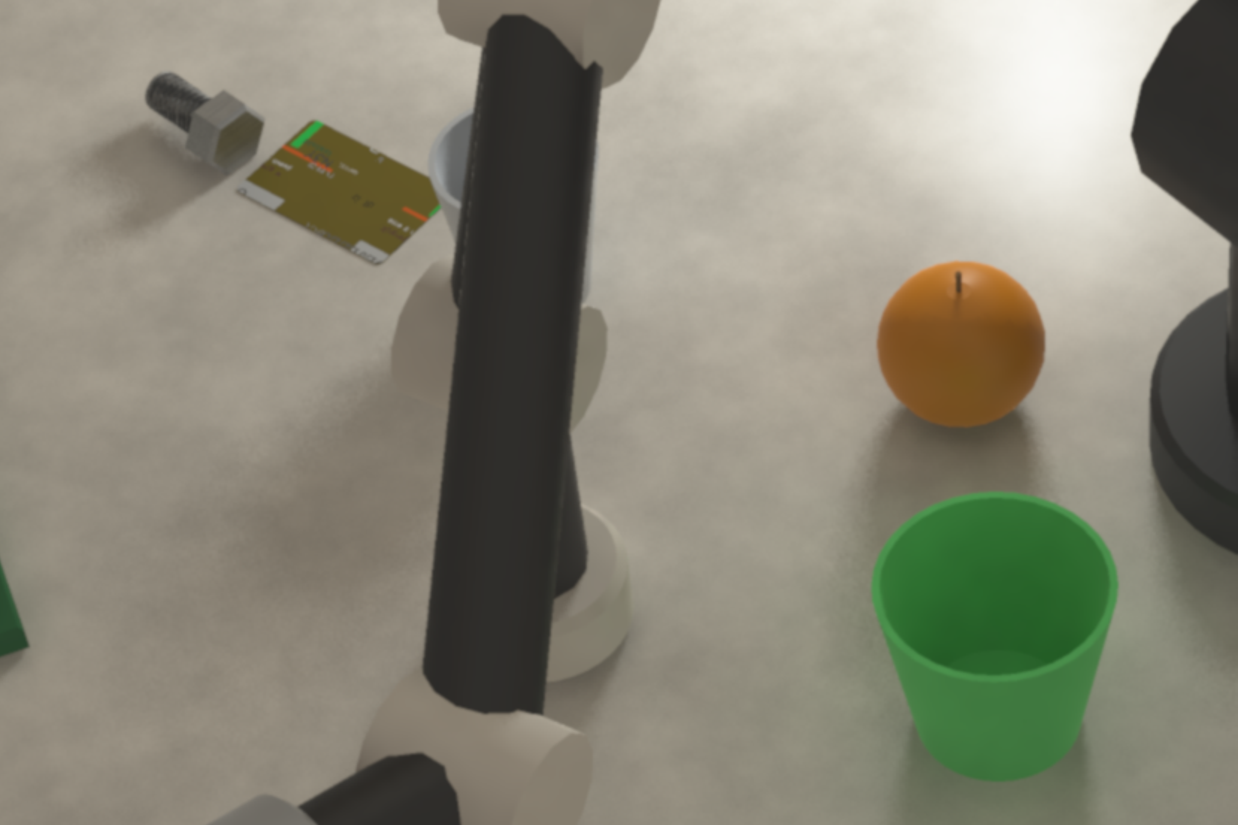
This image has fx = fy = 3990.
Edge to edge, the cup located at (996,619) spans 0.09 m.
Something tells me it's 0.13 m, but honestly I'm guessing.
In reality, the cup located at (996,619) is 0.09 m wide.
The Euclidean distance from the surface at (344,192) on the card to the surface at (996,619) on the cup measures 0.39 m.
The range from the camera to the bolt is 1.78 m.
